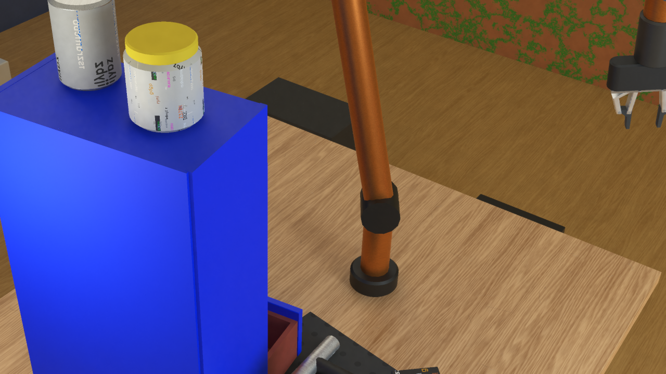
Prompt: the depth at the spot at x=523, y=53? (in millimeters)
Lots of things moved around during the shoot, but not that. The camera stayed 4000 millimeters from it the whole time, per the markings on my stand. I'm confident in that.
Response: The depth is 4000 millimeters.

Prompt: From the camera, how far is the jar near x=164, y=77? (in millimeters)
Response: It's 912 millimeters away.

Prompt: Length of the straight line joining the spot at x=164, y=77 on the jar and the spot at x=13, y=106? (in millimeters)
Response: Straight line: 186 millimeters.

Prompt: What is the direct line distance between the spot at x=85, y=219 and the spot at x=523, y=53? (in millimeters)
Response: It comes to 3237 millimeters.

